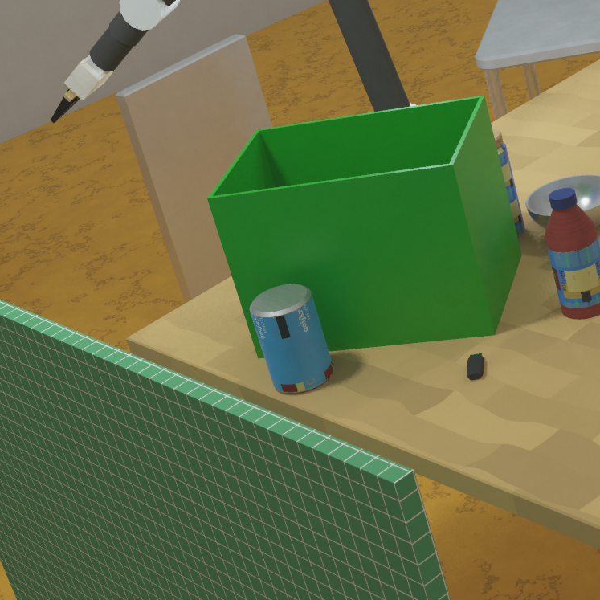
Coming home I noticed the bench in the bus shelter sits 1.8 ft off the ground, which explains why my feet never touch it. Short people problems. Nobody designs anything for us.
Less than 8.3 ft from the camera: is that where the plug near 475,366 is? yes
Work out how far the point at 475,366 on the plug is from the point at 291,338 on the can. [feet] 0.7 ft
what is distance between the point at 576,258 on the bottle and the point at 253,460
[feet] 2 ft
